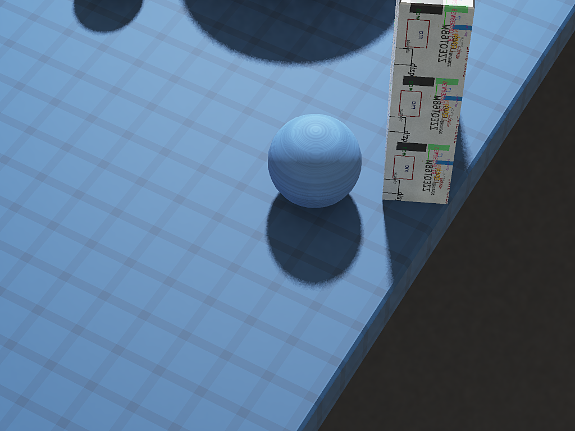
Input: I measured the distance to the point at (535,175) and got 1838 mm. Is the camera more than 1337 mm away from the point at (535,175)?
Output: Yes
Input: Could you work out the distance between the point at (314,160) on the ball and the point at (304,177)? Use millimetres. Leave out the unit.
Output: 11
